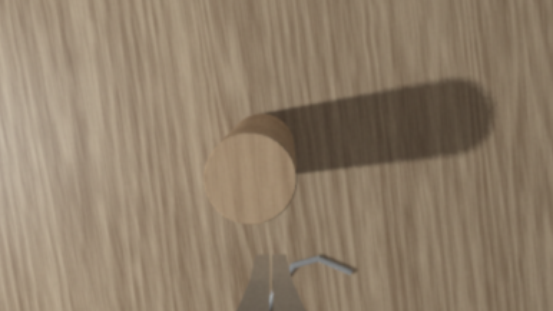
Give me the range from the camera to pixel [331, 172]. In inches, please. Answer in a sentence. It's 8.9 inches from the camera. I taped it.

The distance from the camera to pixel [331, 172] is 8.9 inches.

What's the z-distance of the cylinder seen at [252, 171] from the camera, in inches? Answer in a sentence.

The camera is separated from the cylinder seen at [252, 171] by 6.1 inches.

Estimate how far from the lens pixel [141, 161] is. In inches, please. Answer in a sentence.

Seen from the camera, pixel [141, 161] lies at a depth of 8.9 inches.

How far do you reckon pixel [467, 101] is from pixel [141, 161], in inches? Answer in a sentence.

A string stretched from pixel [467, 101] to pixel [141, 161] would measure 5.1 inches.

